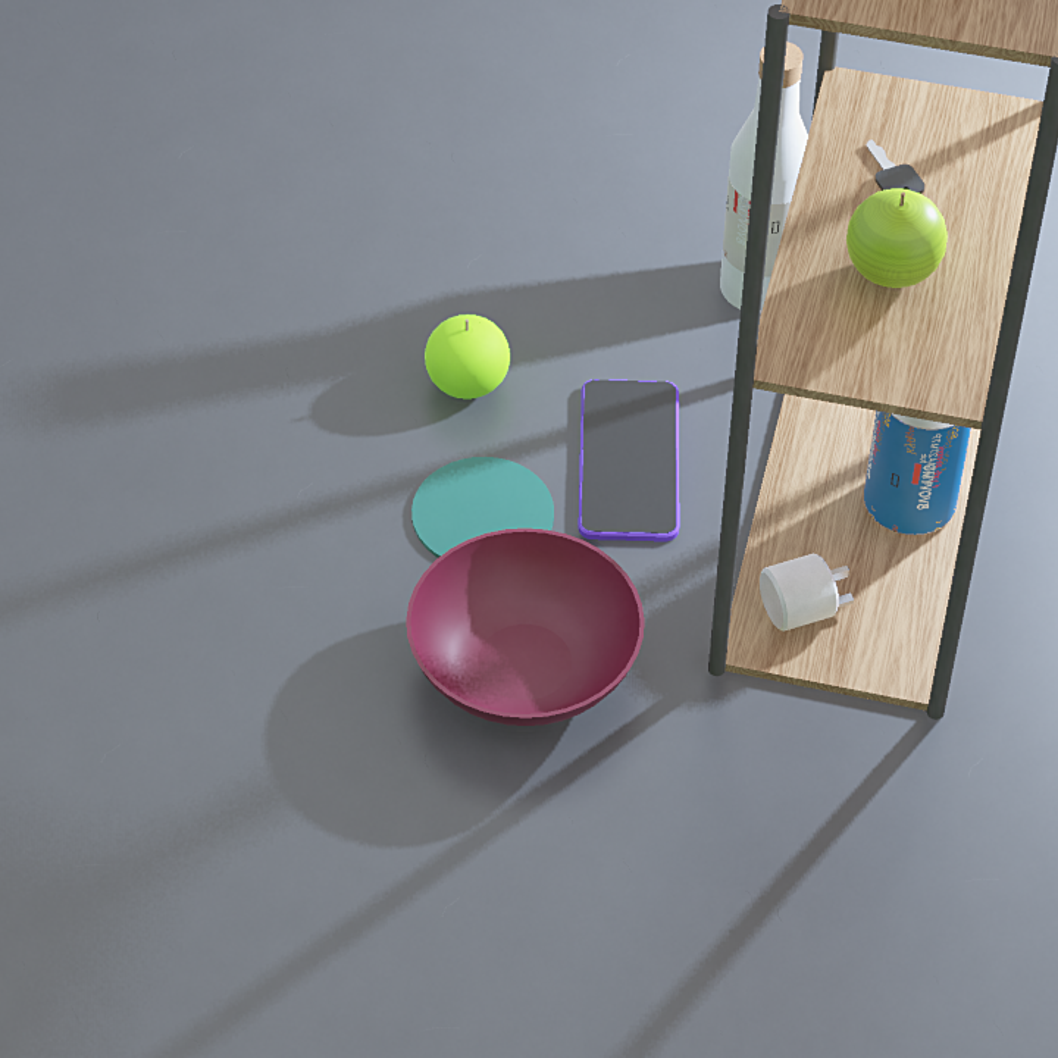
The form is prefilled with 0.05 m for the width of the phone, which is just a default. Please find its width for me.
0.07 m.
